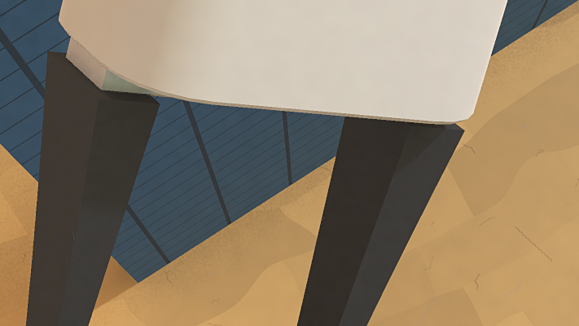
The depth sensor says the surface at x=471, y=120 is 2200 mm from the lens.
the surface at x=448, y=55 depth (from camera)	790 mm
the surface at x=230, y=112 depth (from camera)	1588 mm
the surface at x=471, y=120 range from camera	2200 mm
